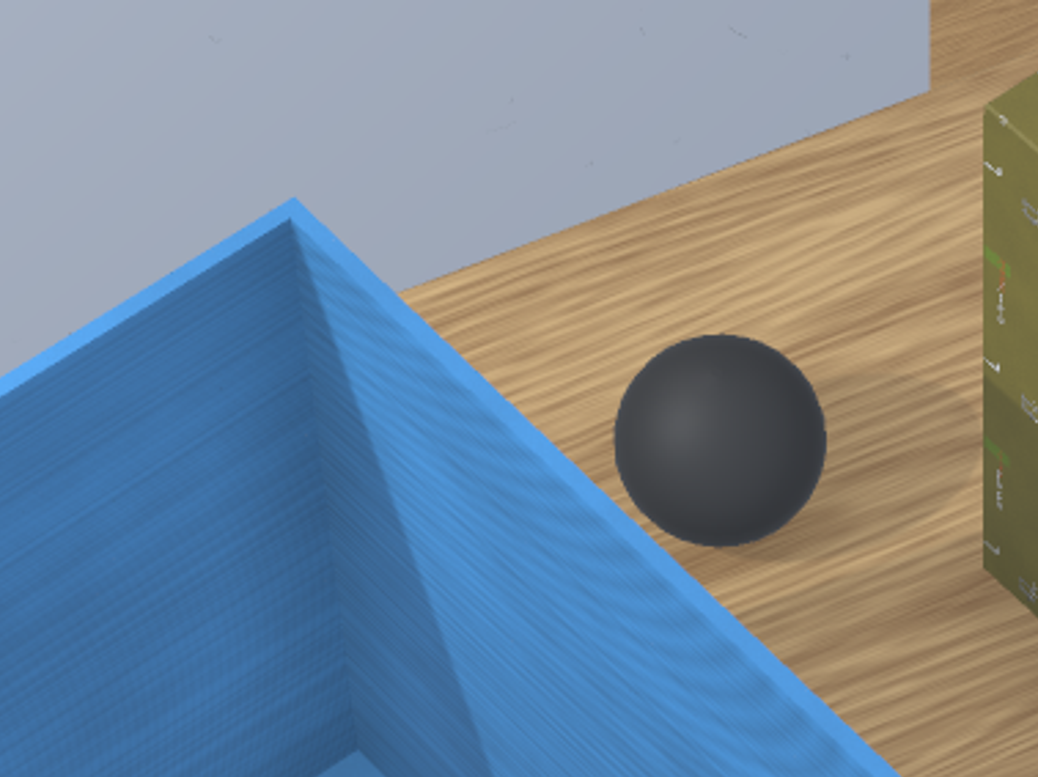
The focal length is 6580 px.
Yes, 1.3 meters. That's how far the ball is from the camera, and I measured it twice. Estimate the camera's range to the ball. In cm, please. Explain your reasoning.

Distance = 130.0 cm (given)
So the depth is 130.0 cm.
